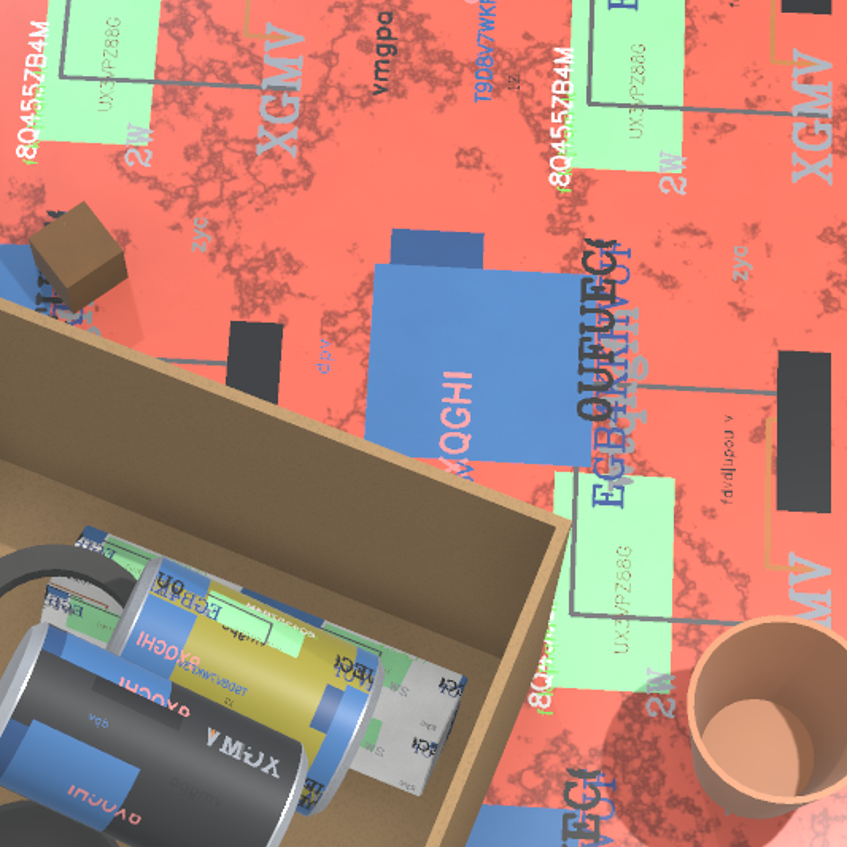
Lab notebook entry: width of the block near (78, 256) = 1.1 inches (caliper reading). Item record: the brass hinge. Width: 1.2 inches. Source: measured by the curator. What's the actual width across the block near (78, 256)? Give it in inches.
1.1
